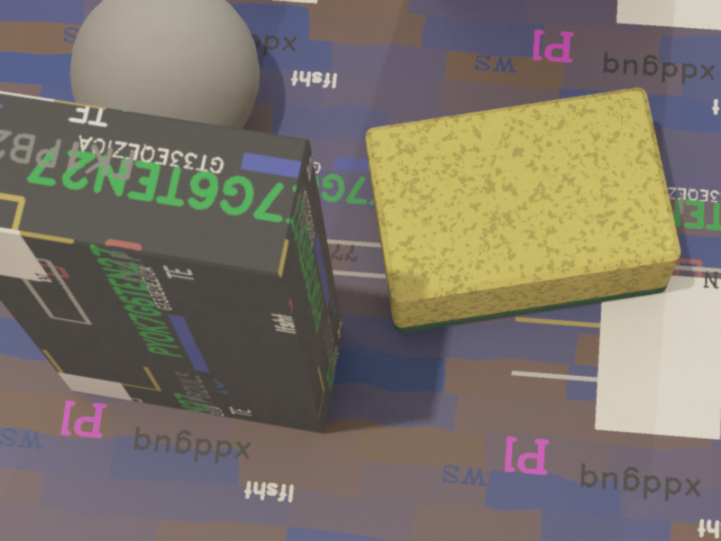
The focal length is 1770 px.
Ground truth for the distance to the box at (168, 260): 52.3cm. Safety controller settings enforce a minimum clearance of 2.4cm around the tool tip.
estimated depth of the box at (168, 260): 52.3cm
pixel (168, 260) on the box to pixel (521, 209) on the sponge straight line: 20.9cm
